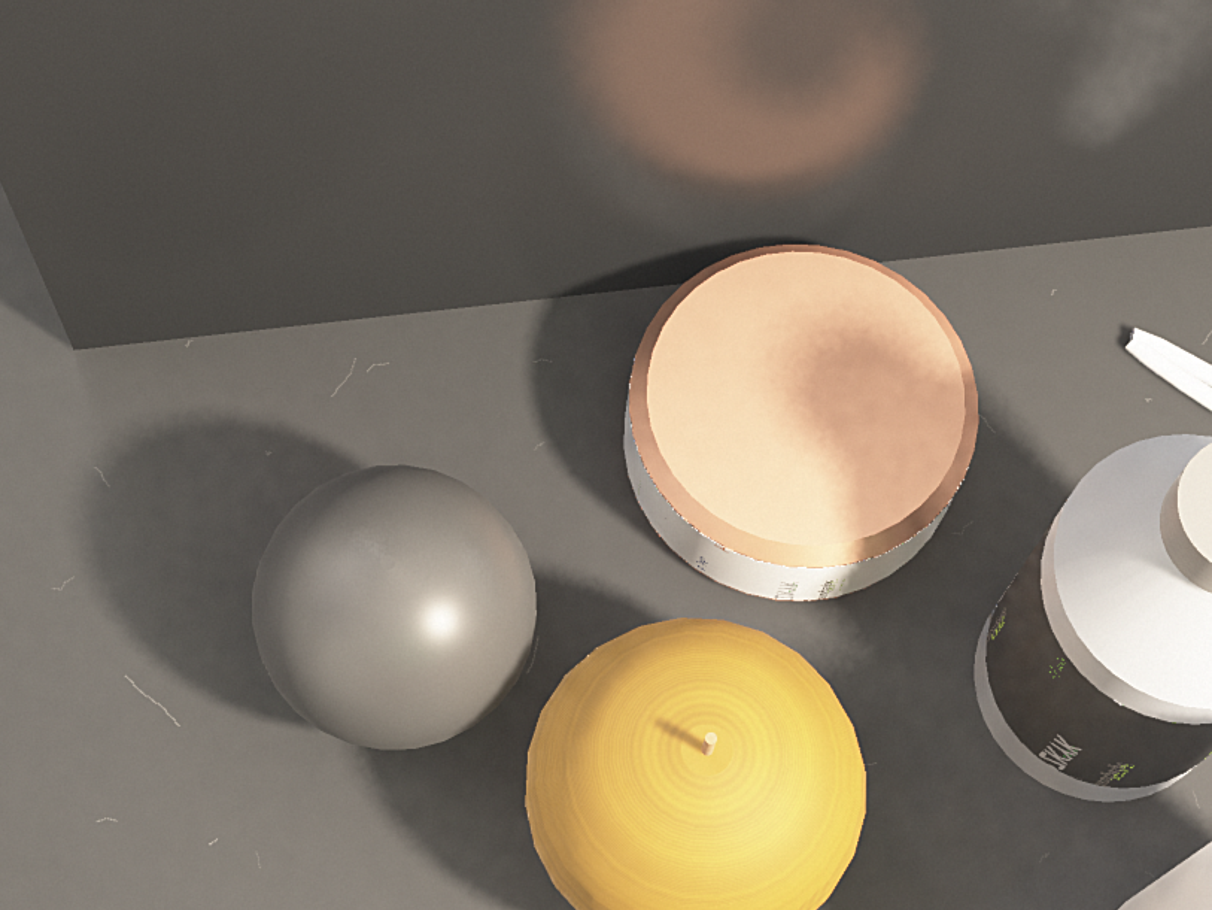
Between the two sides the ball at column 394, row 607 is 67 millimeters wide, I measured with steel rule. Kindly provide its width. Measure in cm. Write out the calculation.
Real size ~ 6.7 cm, as given
There's nothing to calculate: the width is 6.7 cm.
